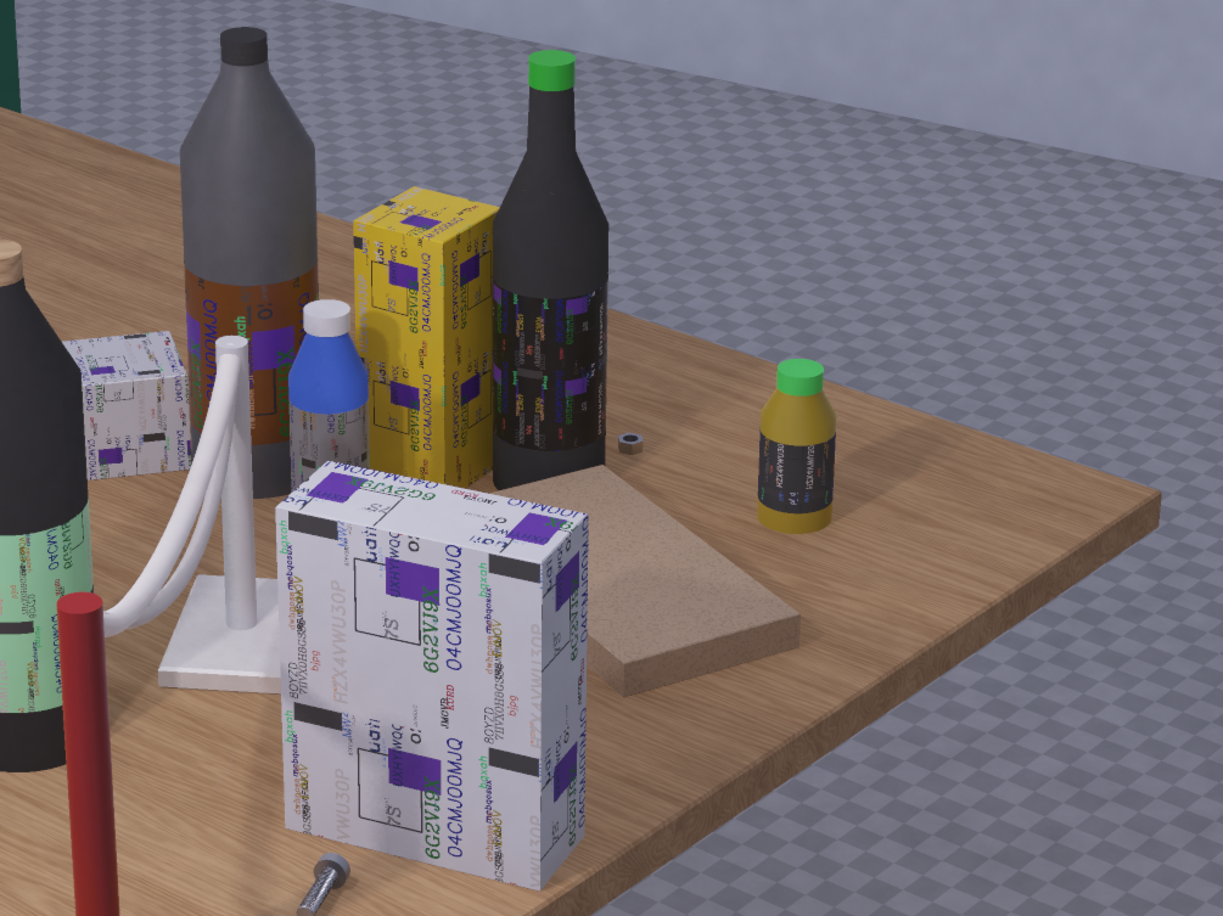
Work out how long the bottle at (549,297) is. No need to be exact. Probably 29 centimetres.
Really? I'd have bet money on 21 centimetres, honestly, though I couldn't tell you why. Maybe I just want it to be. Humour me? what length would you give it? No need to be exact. It's about 29 centimetres long.
